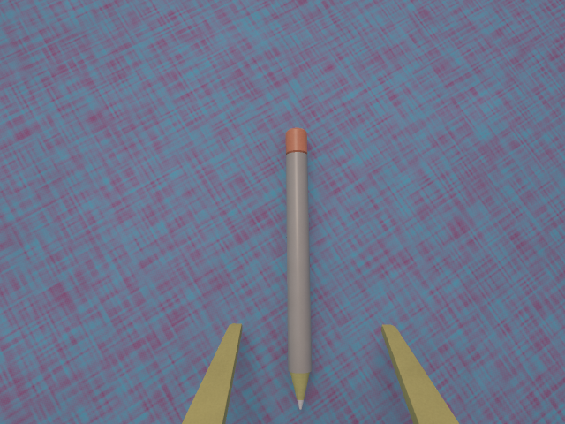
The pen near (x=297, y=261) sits 164 mm from the camera.
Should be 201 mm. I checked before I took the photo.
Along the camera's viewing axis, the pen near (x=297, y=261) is 201 mm out.
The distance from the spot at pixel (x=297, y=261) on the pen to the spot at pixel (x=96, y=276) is 117 mm.
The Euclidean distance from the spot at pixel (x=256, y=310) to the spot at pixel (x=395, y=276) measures 88 mm.
